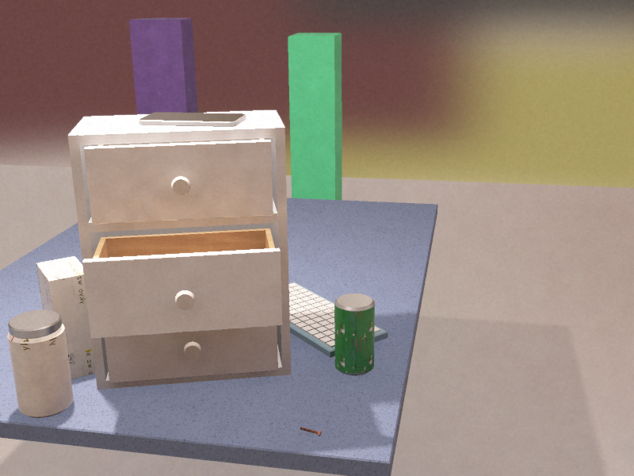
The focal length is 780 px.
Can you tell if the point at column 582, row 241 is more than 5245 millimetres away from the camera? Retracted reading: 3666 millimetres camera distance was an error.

no

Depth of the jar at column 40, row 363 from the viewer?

Roughly 1136 millimetres.

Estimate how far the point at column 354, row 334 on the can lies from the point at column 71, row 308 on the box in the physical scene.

456 millimetres

